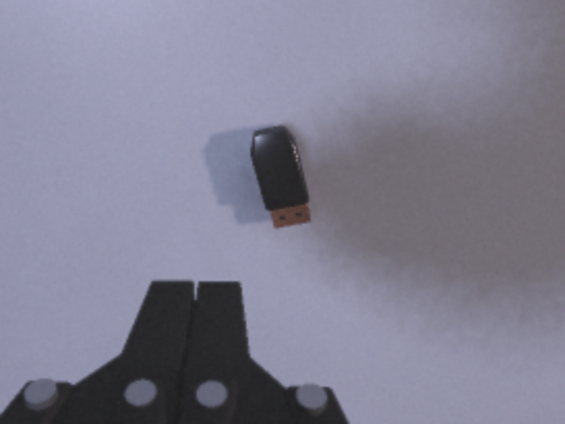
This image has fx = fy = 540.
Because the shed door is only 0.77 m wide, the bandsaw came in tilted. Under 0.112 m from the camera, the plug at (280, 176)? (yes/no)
No.
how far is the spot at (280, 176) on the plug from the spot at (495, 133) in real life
Around 0.077 m.
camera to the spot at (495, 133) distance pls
Around 0.192 m.
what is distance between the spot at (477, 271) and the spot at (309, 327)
Around 0.071 m.
